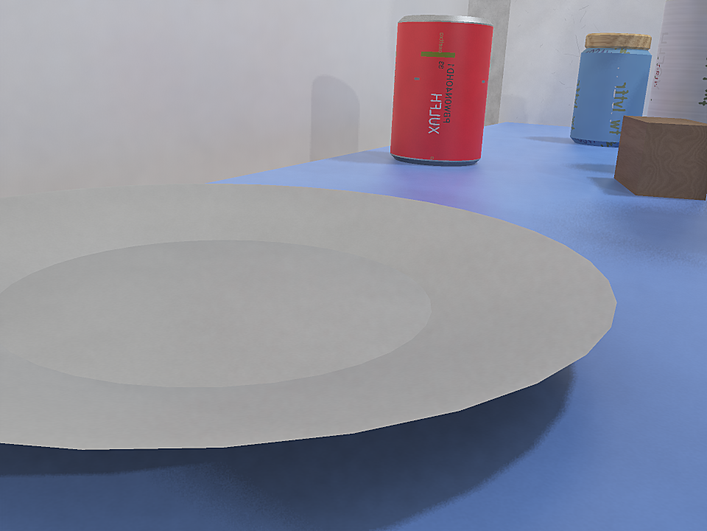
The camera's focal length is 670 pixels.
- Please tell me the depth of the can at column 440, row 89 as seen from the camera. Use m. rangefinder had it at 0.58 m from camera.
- 0.58 meters
